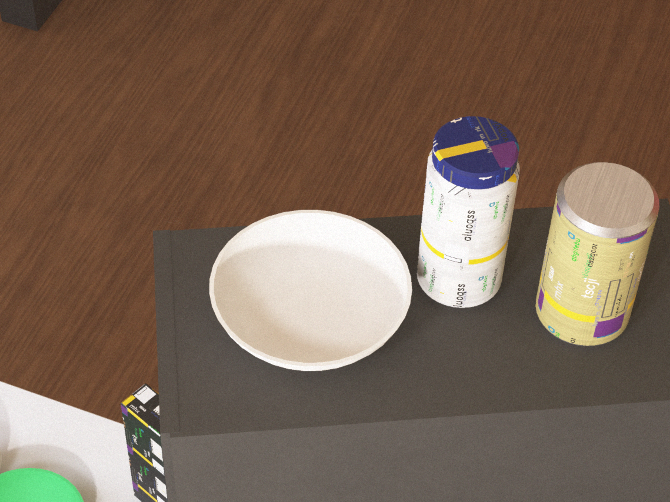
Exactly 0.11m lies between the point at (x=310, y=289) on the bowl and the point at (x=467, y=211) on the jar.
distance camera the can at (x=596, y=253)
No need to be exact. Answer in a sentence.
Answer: The camera is 0.74m from the can at (x=596, y=253).
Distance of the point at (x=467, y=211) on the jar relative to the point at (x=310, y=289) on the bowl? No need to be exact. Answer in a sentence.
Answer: You said it's 0.11m.
